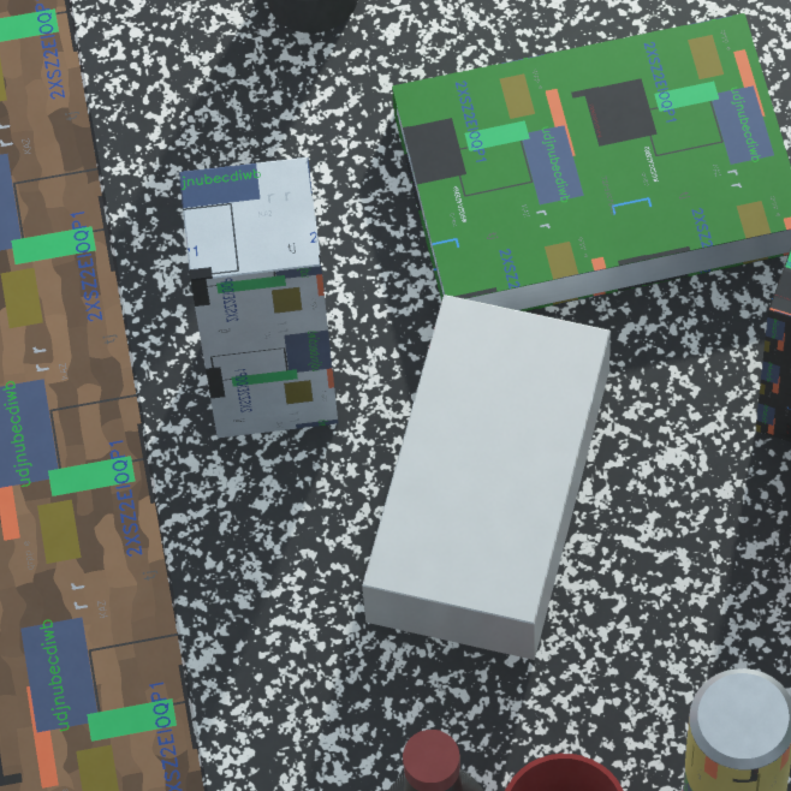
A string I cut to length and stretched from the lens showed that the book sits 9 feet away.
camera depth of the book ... 9 feet
